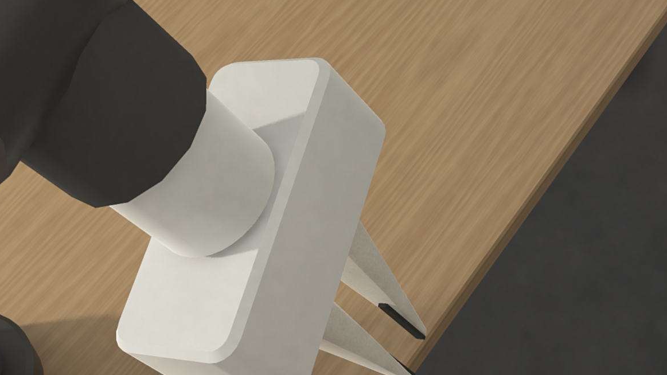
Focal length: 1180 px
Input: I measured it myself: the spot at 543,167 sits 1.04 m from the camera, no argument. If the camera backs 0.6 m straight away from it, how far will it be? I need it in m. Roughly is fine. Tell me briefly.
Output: That would be 1.64 m.
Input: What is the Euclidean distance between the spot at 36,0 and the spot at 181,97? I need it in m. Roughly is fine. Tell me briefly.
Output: The spot at 36,0 and the spot at 181,97 are 0.07 m apart.
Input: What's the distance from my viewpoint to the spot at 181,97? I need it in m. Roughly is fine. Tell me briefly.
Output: The distance between the lens and the spot at 181,97 is 0.39 m.
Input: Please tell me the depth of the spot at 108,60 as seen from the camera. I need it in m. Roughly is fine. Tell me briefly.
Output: The z-distance from the camera to the spot at 108,60 is 0.36 m.
